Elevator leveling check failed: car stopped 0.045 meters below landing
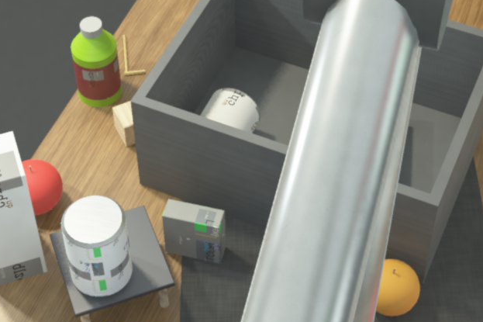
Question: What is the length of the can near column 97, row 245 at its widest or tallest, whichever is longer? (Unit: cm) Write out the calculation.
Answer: Depth ≈ 134.4 cm
Endpoints: (88, 196), (108, 295)
Size in the image = sqrt((108 - 88)^2 + (295 - 196)^2) = 101 px
Focal length ≈ 1150 px
Actual size = depth * size in the image / focal length = 134.4 * 101 / 1150 = 11.8 cm
